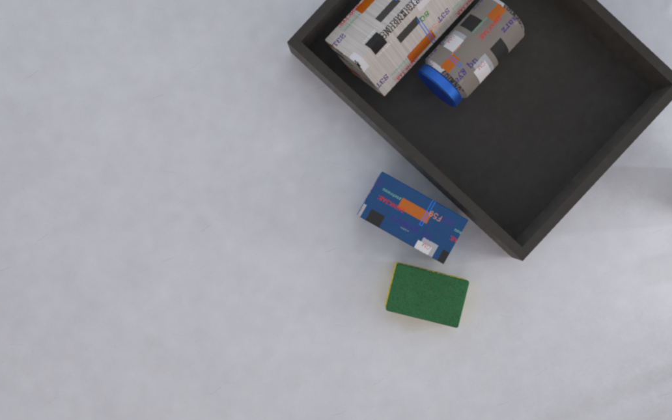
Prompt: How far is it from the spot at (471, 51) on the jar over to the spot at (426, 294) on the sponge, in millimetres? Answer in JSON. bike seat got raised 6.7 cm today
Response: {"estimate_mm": 314}

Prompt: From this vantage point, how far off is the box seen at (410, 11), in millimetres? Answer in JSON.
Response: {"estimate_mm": 1079}

